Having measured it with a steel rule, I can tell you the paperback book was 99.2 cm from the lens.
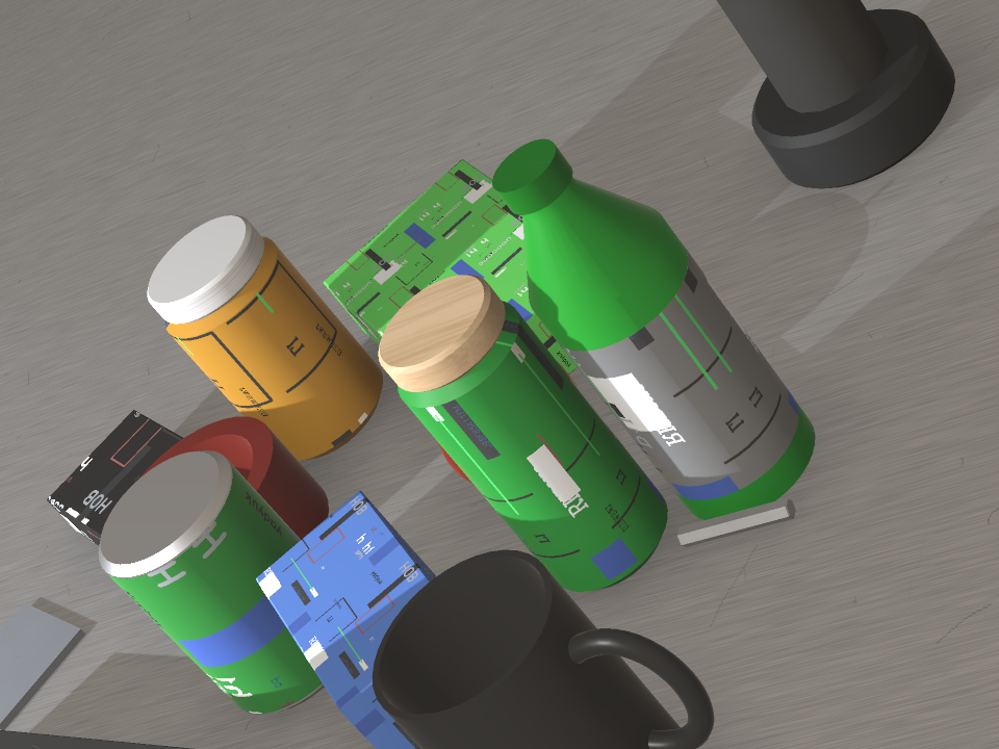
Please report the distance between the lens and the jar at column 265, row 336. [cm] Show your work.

Actual size ~ 6.9 cm
Edges: (215, 384), (316, 293)
Apparent size = sqrt((316 - 215)**2 + (384 - 293)**2) = 136 px
Focal length ~ 2570 px
Distance from the camera = focal length * actual size / apparent size = 2570 * 6.9 / 136 = 130.4 cm
